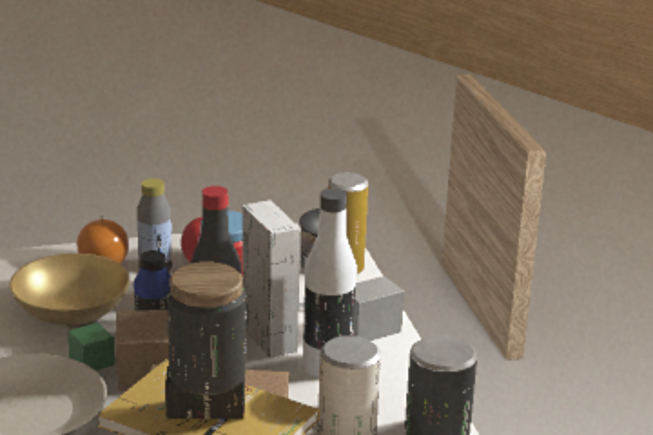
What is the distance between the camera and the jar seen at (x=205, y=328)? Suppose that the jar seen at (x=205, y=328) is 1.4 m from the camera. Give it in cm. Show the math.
Depth = 140.0 cm (as stated)
No estimate is needed, so the answer is 140.0 cm.
